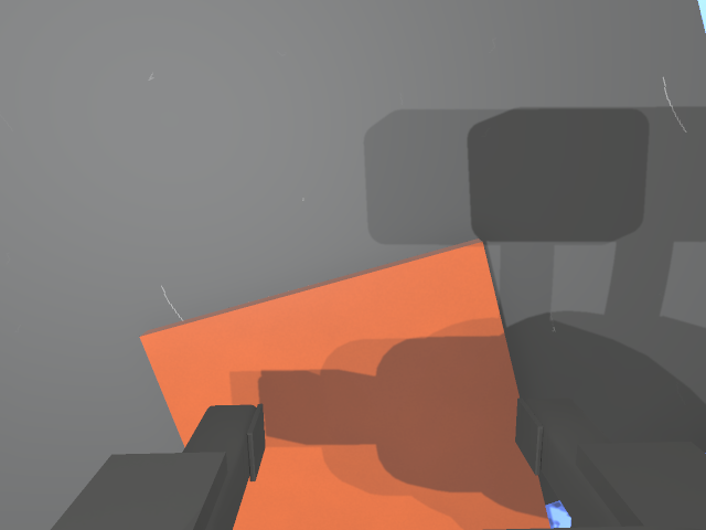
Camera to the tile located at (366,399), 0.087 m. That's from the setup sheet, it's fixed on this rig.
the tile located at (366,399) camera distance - 0.087 m
